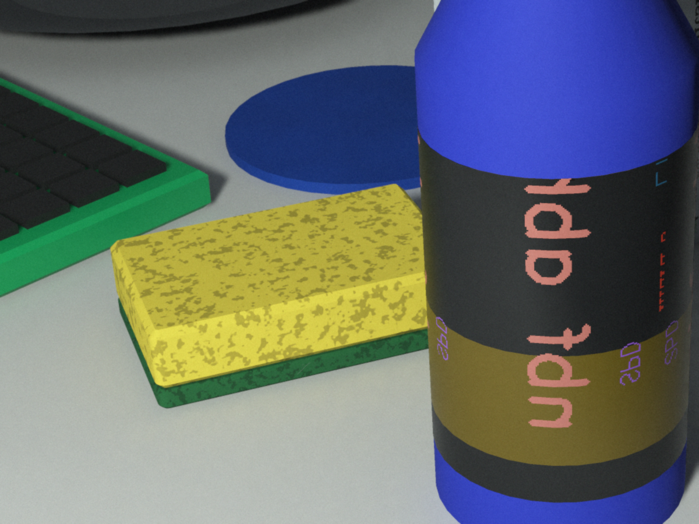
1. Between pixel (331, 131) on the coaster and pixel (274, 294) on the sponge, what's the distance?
about 5.9 inches
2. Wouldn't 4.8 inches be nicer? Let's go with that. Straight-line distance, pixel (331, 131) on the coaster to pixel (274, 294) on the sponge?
about 5.9 inches
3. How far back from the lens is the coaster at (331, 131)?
about 23.6 inches
